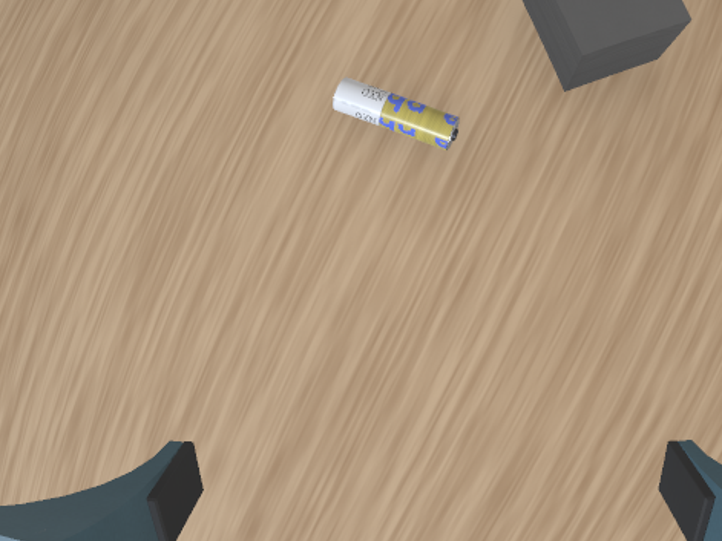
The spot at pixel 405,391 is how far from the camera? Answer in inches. Roughly 9.5 in.
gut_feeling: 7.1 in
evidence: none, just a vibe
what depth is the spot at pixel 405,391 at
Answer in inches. Roughly 9.5 in.
